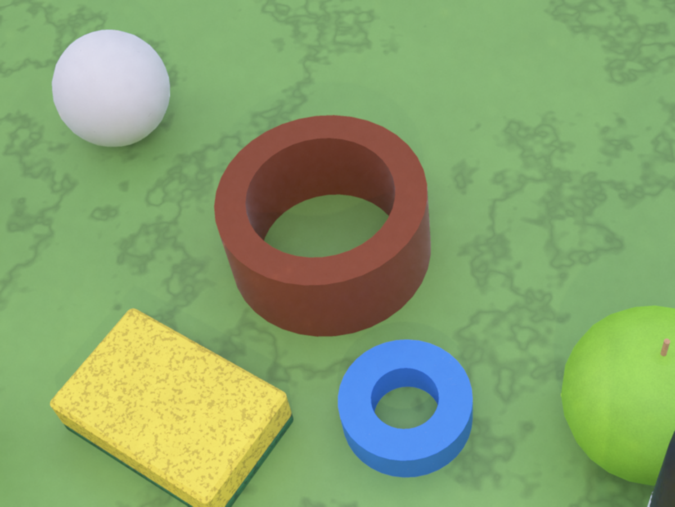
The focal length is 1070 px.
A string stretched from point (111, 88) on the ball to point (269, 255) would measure 14.5 cm.
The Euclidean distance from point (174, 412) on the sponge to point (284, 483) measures 6.2 cm.
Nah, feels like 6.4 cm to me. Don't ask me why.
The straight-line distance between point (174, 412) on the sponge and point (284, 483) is 6.2 cm.
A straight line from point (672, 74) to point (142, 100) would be 30.6 cm long.
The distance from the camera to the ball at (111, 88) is 58.9 cm.
